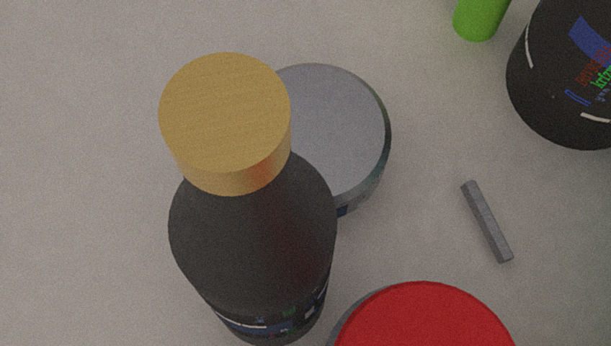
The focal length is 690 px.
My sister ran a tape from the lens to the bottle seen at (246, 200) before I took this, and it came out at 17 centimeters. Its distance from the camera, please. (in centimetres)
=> 17
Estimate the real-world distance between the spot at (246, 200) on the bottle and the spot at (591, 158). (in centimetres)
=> 28.4
